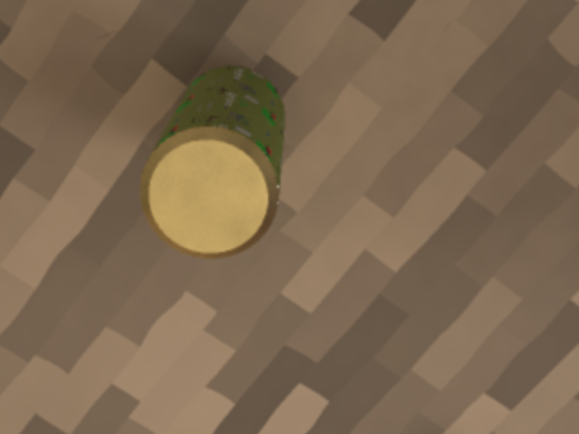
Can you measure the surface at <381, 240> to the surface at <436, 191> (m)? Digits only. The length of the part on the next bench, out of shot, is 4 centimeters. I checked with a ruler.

0.039

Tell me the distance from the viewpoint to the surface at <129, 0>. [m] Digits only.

0.473

